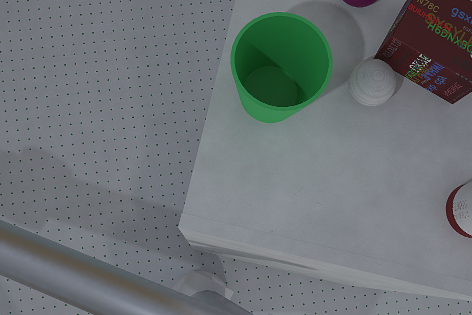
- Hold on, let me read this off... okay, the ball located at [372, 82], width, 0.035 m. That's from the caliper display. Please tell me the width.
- 0.035 m
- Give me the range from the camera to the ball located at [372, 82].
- 0.448 m
